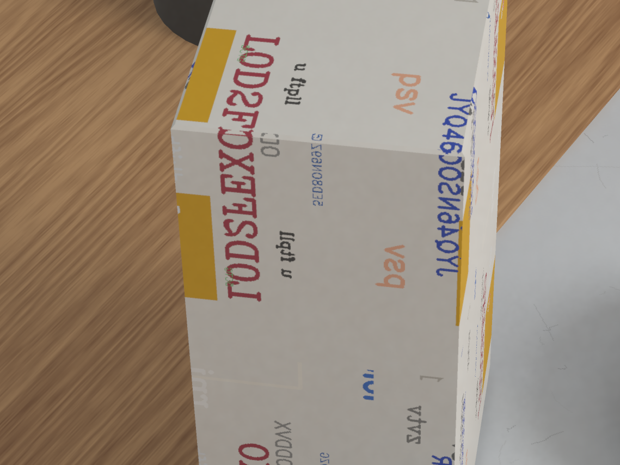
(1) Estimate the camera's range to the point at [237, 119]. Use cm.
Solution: 48.9 cm.
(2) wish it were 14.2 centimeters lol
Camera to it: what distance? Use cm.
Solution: 48.9 cm.
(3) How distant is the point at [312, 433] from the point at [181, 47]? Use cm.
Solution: 26.2 cm.
